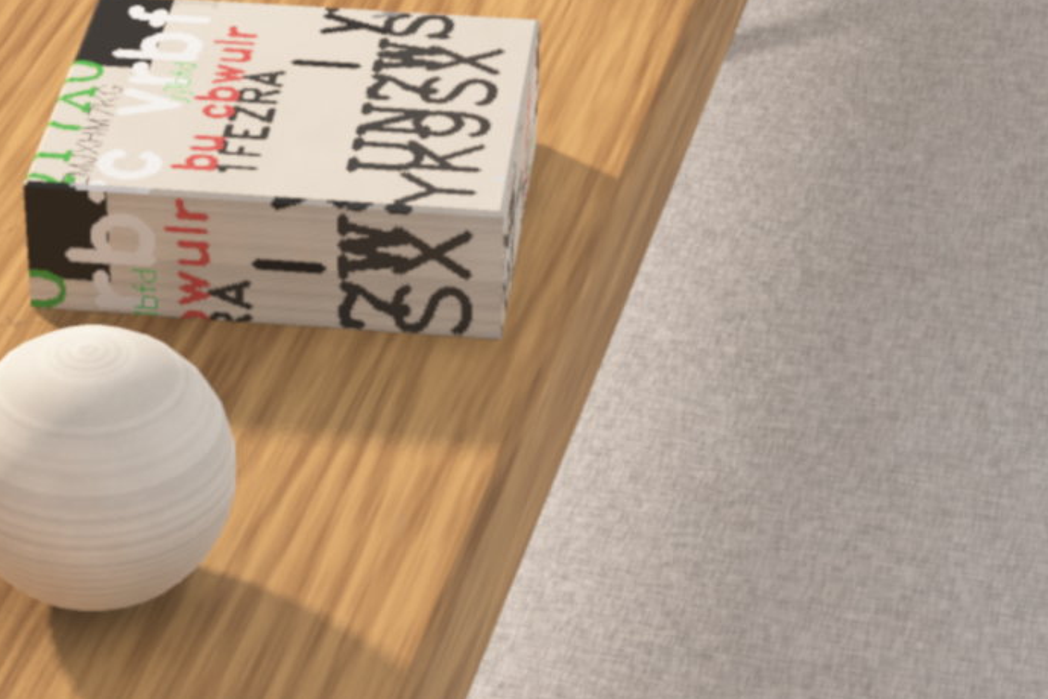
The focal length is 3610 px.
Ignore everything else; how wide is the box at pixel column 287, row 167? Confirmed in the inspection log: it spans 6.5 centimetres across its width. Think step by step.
True size: about 6.5 cm, as given
No estimate is needed, so the answer is 6.5 cm.
